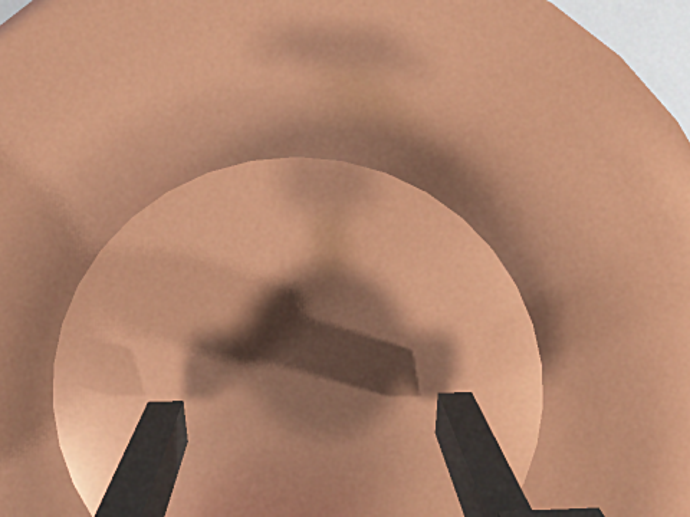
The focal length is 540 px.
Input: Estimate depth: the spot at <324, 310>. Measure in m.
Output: I'd estimate 0.15 m.
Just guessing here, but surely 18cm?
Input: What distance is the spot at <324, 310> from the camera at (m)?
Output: It's 0.15 m away.
